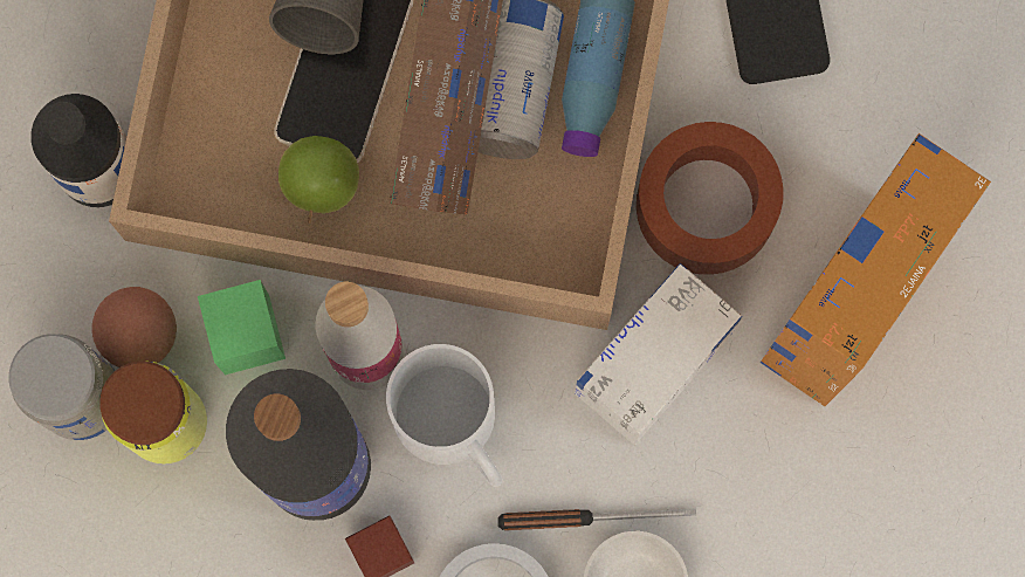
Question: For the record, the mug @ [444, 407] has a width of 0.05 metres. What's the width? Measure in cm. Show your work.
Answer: True span = 5.0 cm (your figure)
There's nothing to calculate: the width is 5.0 cm.
